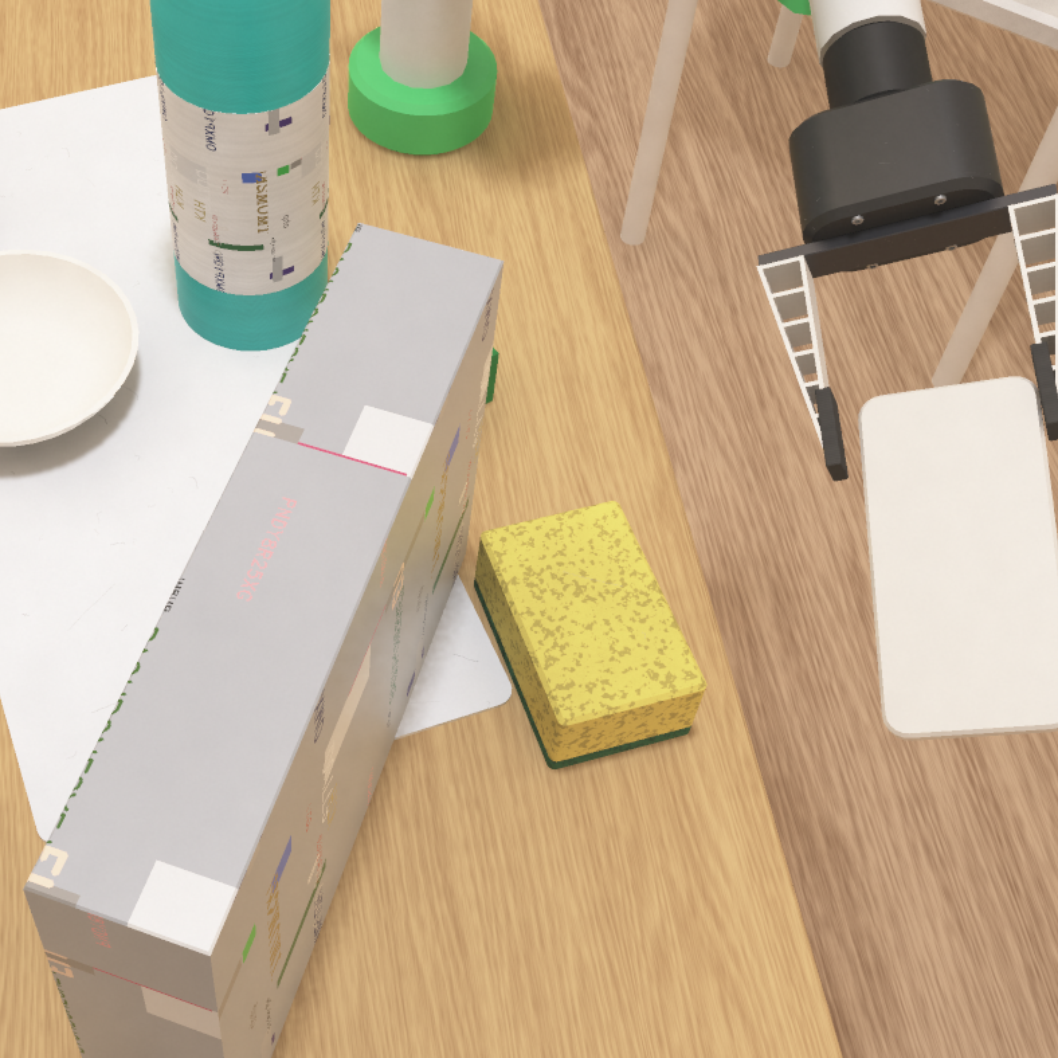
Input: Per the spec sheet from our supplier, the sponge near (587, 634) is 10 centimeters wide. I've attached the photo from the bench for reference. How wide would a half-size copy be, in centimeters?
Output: Going by the figure you gave, it's 5 centimeters.
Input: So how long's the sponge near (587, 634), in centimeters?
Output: 14.7 centimeters end to end.
